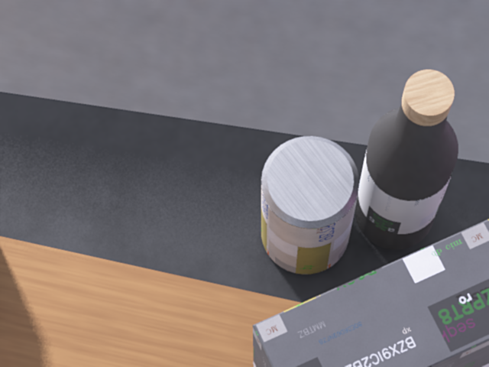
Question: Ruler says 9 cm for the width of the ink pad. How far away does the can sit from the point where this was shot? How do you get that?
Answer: True span ≈ 6.5 cm
Edge pixels: (261, 205), (355, 205)
Span in the image = 355 - 261 = 94 px
Focal length ≈ 1400 px
Depth = focal length × true span / span in the image = 1400 × 6.5 / 94 = 96.8 cm
